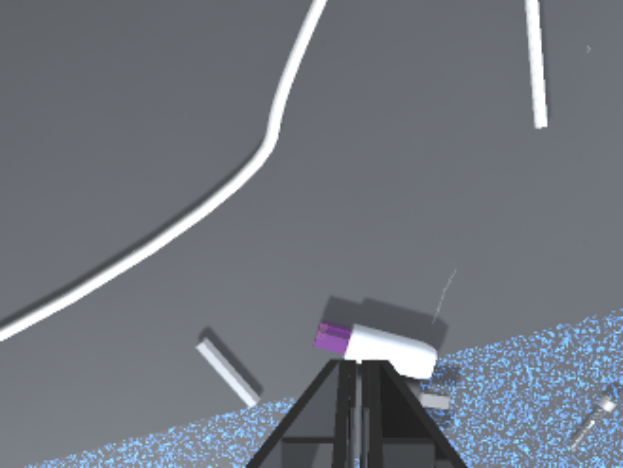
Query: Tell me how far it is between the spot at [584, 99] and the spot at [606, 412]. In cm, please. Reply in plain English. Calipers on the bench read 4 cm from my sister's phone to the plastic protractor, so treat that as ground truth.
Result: The straight-line distance between the spot at [584, 99] and the spot at [606, 412] is 15 cm.
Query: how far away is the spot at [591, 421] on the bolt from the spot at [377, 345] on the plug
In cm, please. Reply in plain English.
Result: Measured point to point, the spot at [377, 345] on the plug and the spot at [591, 421] on the bolt are 11 cm apart.
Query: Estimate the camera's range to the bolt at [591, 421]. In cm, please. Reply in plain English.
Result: Relative to the camera, the bolt at [591, 421] sits at a depth of 43 cm.
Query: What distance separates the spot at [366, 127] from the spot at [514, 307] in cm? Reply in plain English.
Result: From the spot at [366, 127] to the spot at [514, 307] it is 11 cm.
